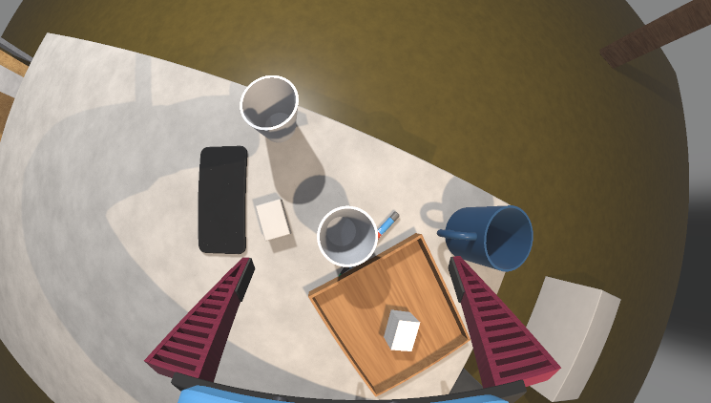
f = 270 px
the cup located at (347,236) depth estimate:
39 cm
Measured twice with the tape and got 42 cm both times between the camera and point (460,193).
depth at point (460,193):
42 cm
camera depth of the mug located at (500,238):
39 cm
